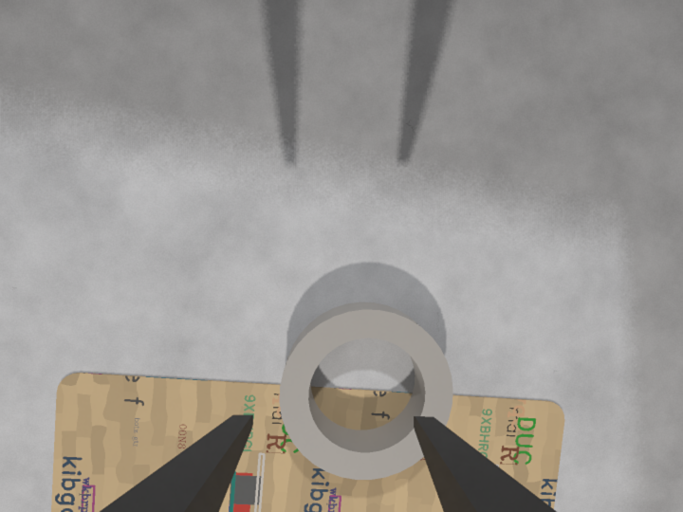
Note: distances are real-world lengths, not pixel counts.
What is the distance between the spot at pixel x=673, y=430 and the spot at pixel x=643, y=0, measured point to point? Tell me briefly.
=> Roughly 322 millimeters.
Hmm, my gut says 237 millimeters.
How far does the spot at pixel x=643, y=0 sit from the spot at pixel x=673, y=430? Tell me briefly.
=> Straight line: 322 millimeters.
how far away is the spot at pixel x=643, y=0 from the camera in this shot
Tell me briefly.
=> Its depth is about 222 millimeters.
